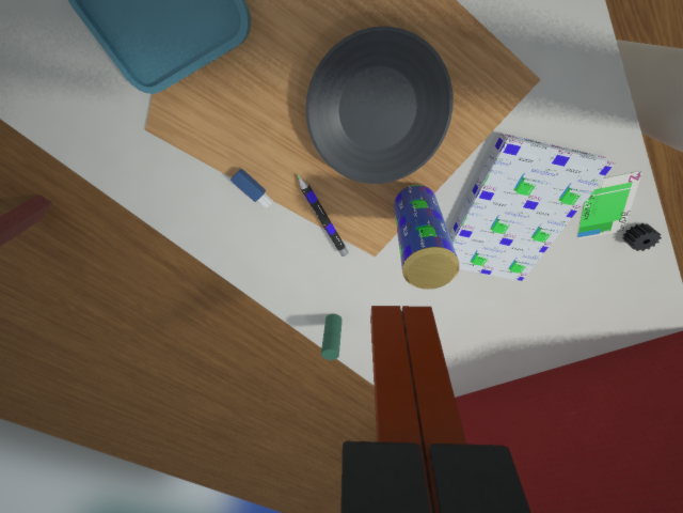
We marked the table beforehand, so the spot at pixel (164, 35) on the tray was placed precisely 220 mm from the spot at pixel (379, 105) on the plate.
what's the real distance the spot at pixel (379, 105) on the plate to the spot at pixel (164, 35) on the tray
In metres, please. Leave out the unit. 0.22
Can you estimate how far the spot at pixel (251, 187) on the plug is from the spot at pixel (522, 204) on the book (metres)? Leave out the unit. 0.333
